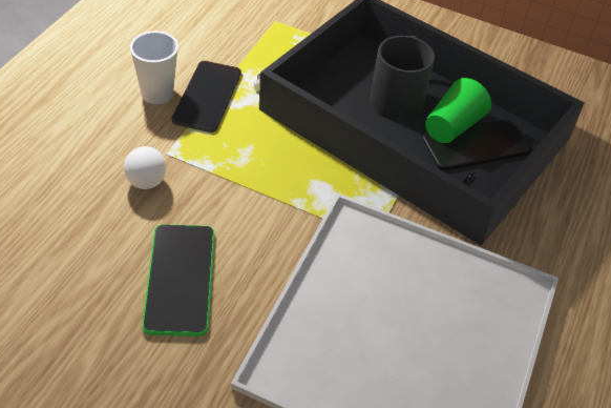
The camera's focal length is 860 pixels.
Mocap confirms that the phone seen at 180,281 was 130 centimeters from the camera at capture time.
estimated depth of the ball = 139 centimeters
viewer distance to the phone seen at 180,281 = 130 centimeters
